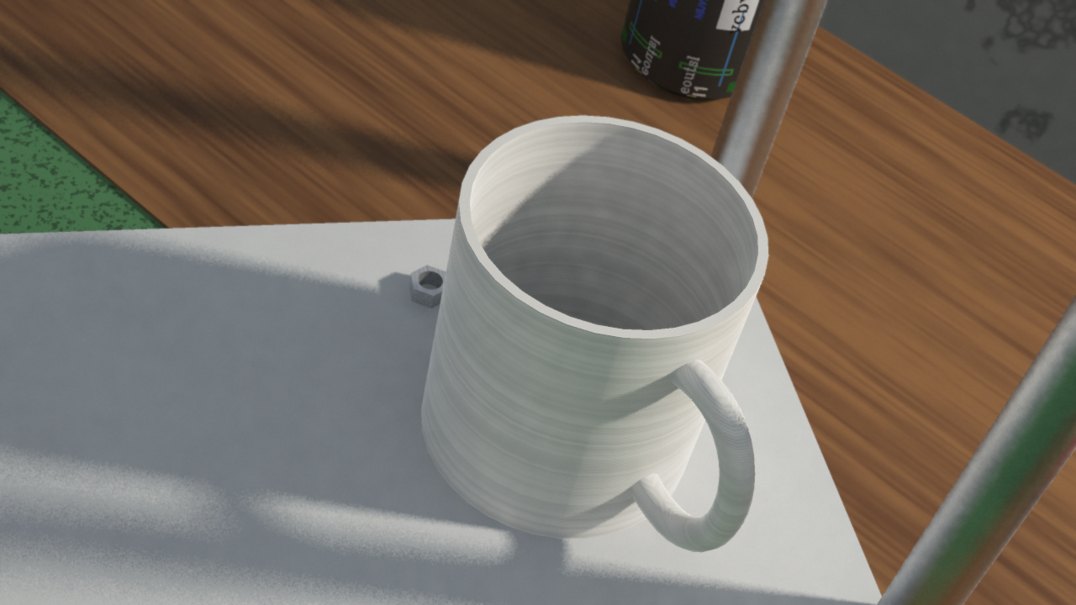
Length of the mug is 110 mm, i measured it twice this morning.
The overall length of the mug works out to 110 mm.
